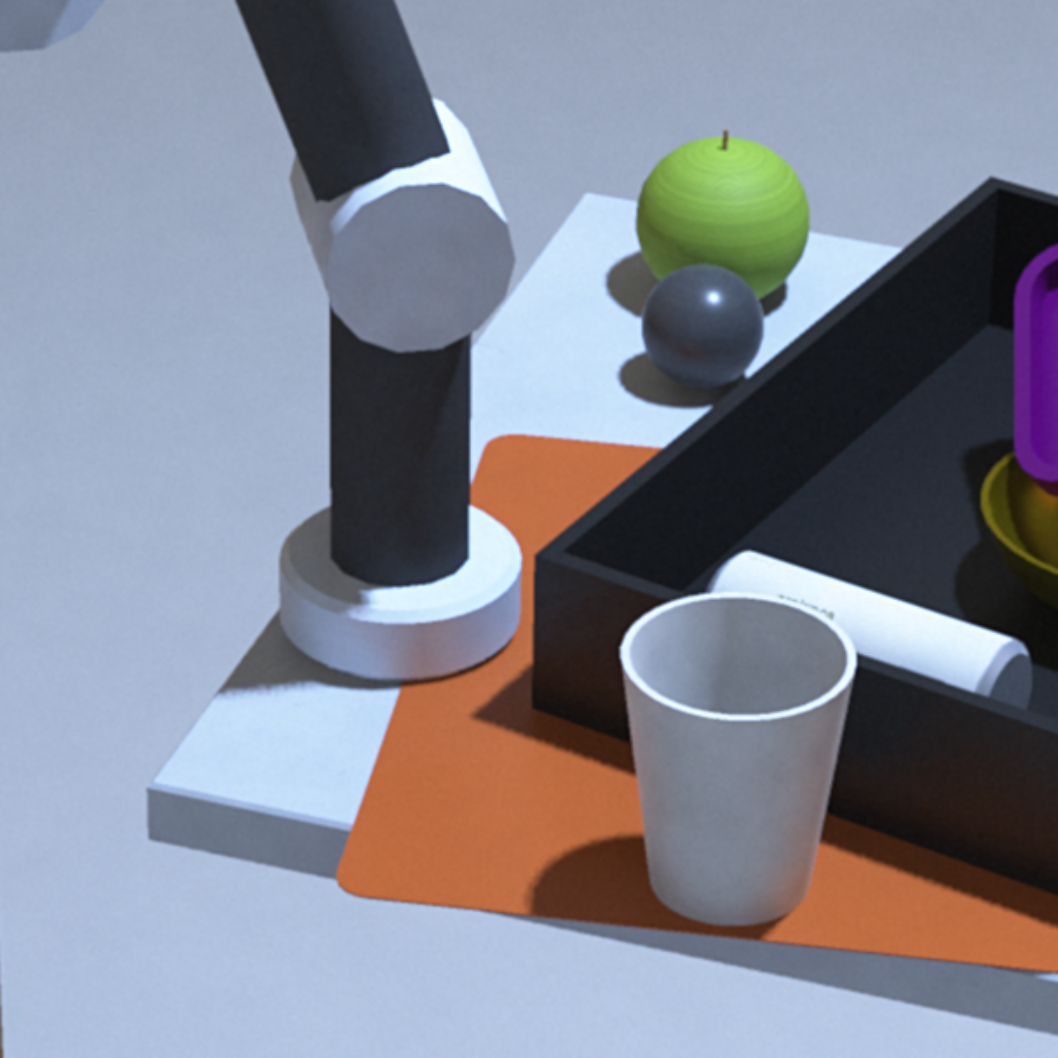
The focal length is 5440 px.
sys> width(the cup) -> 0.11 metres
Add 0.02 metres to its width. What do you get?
0.13 metres

